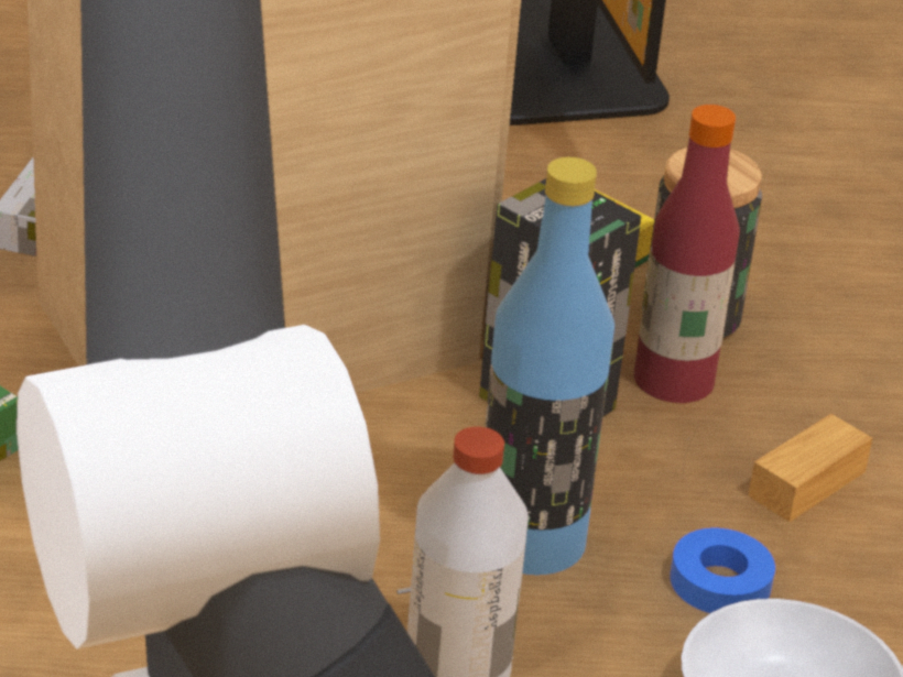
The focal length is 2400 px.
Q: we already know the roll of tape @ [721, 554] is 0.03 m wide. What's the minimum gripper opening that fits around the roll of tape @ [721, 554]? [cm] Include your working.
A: Actual size = 3.0 cm, as given
So the width is 3.0 cm.
